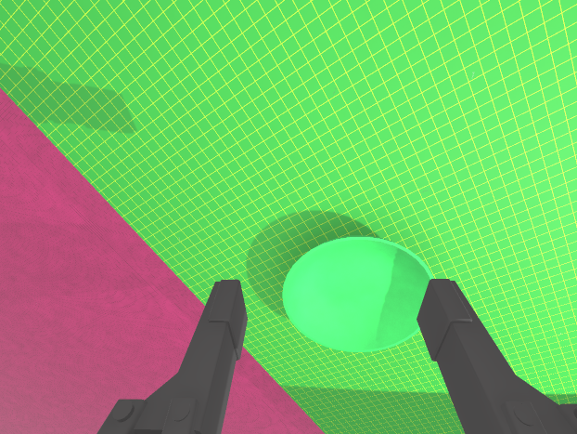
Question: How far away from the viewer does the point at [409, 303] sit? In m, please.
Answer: 0.289 m

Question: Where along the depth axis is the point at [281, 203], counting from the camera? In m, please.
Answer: 0.272 m

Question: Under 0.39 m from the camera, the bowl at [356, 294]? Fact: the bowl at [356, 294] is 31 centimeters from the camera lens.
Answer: Yes

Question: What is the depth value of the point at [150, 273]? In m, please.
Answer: 1.286 m

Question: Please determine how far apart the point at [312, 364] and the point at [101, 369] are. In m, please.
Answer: 1.813 m

